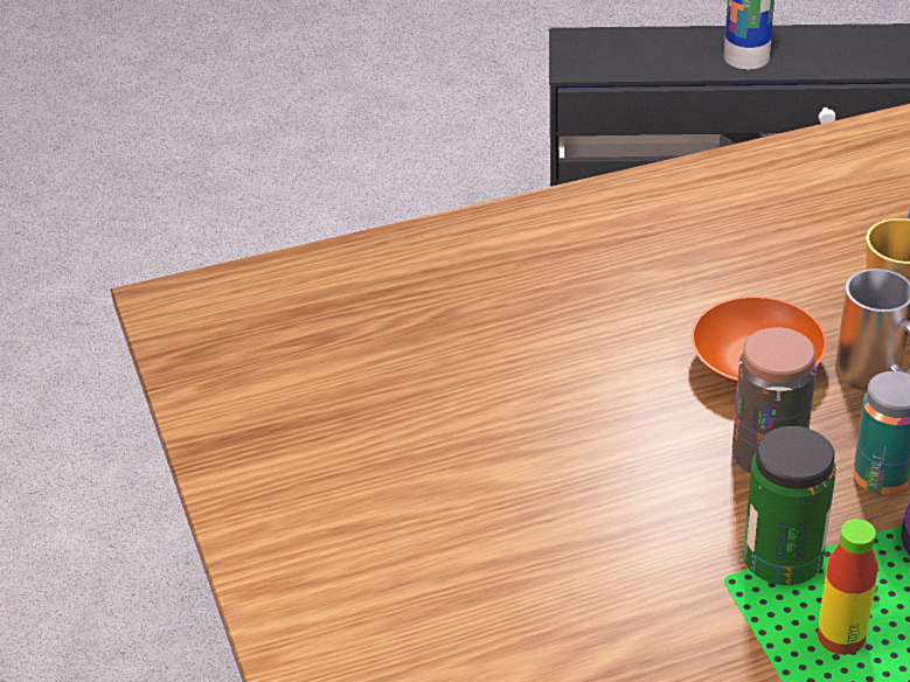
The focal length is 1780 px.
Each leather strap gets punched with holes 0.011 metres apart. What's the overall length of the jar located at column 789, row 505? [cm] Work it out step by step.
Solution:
Depth ≈ 166.3 cm
Edges: (780, 584), (798, 426)
Apparent size = √((798 − 780)² + (584 − 426)²) = 159 px
True size = depth × apparent size ÷ focal length = 166.3 × 159 ÷ 1780 = 14.9 cm
